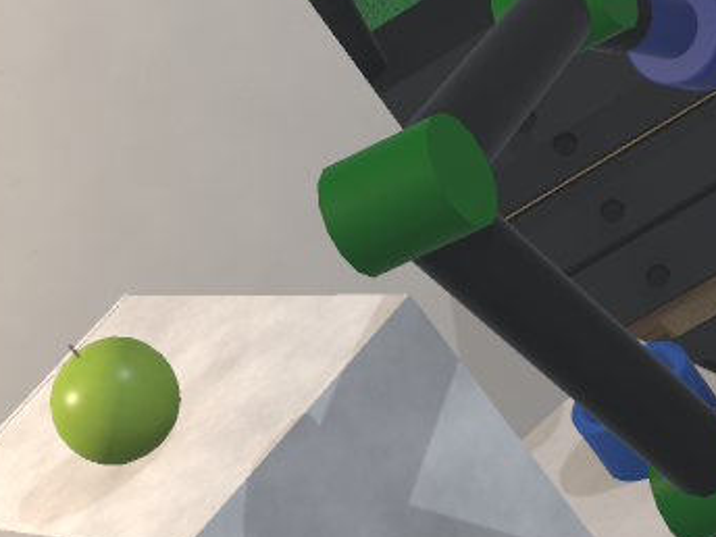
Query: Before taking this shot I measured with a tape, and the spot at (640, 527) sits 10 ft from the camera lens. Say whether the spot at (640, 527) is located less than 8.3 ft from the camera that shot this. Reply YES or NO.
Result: NO
